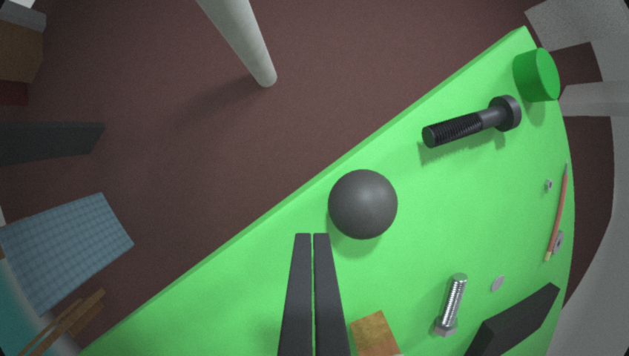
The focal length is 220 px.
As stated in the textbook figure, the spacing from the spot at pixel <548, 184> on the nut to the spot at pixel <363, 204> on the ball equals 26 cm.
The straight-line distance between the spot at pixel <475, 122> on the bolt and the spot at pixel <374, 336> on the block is 18 cm.
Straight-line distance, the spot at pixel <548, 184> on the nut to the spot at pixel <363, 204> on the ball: 26 cm.
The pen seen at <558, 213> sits 17 cm from the camera.
